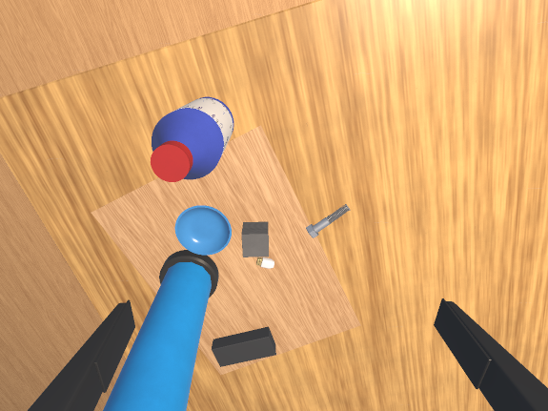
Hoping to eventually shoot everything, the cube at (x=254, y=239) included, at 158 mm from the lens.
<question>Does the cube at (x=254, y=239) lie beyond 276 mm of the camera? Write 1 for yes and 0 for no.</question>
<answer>1</answer>
